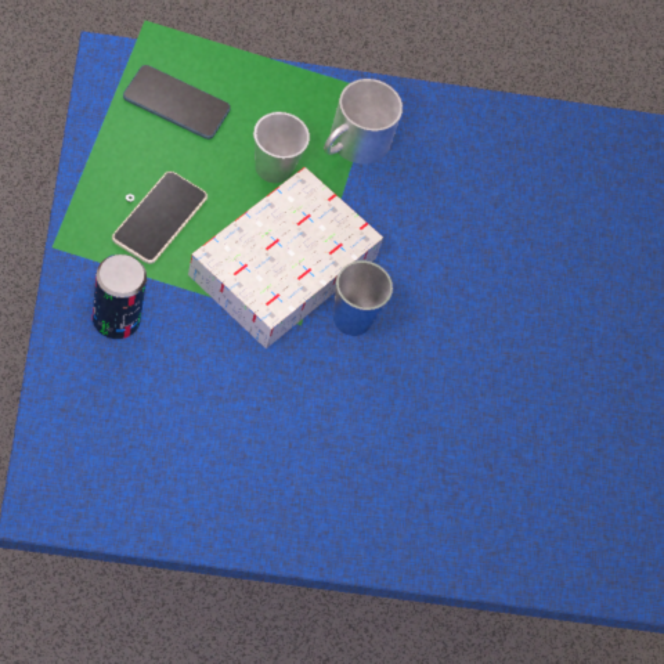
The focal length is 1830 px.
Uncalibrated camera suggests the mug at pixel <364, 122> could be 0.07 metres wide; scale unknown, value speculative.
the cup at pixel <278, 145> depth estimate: 2.64 metres
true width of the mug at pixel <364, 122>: 0.09 metres
